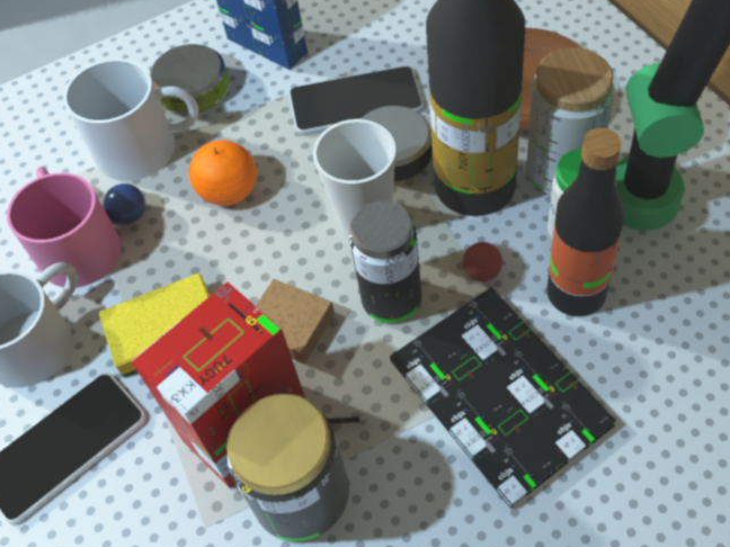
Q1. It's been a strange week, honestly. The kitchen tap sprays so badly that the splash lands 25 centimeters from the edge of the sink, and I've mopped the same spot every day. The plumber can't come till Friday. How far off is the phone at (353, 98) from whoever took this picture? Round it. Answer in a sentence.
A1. The phone at (353, 98) sits 109 centimeters from the camera.

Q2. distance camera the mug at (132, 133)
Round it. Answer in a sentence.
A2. The distance from the camera to the mug at (132, 133) is 101 centimeters.

